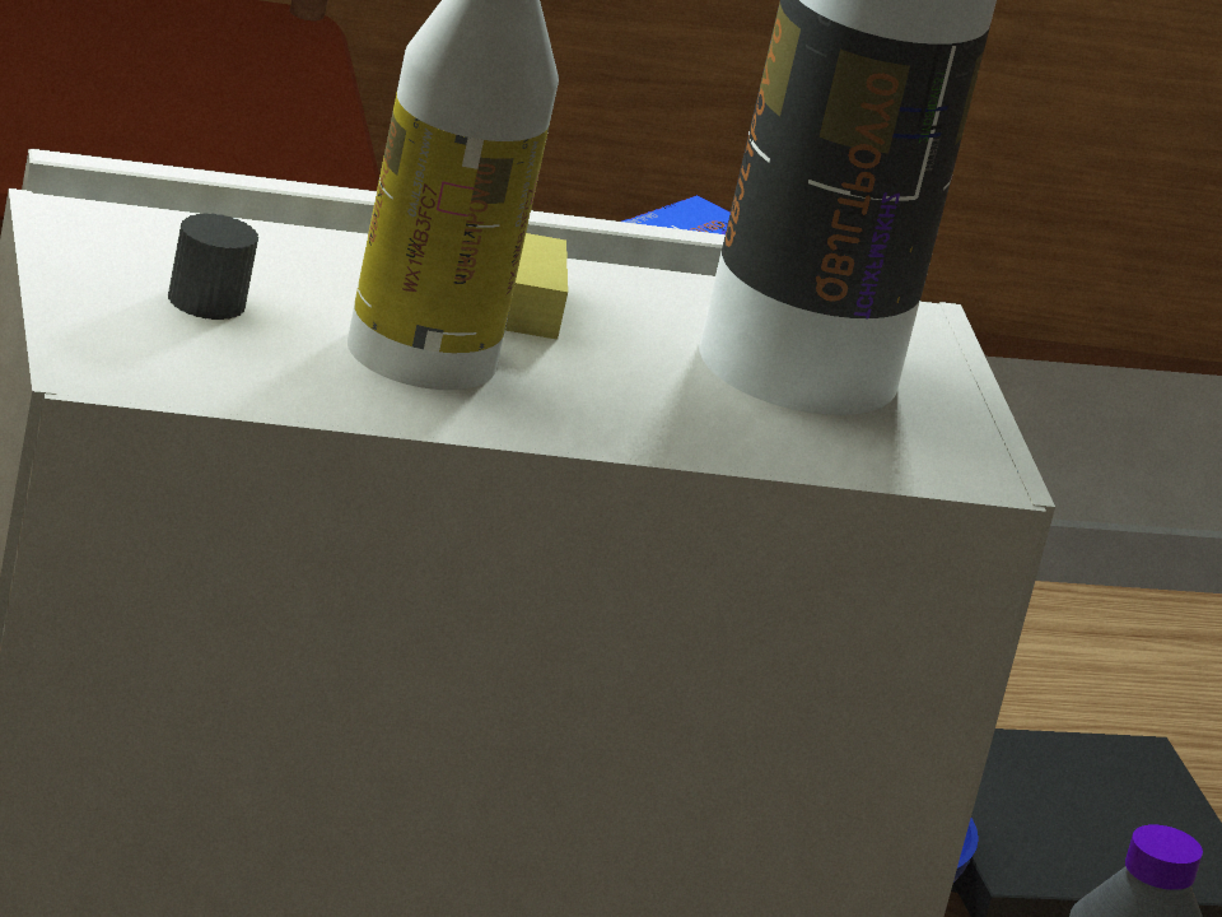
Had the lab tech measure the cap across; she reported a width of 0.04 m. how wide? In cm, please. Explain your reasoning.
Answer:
Real size = 4.0 cm (your figure)
No estimate is needed, so the answer is 4.0 cm.
